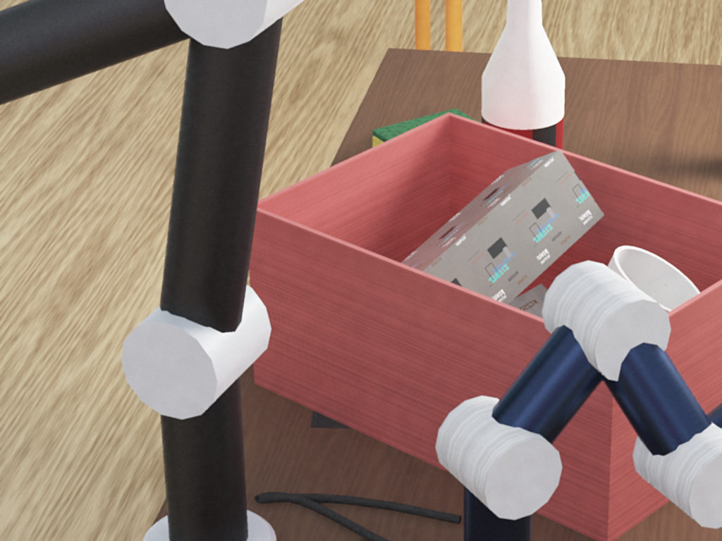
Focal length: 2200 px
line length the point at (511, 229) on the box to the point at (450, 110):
0.56 m.
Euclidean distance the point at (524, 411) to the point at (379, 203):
0.55 m.
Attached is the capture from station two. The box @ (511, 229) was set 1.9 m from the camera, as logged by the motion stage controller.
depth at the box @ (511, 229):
1.9 m.
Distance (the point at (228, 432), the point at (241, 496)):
0.06 m.
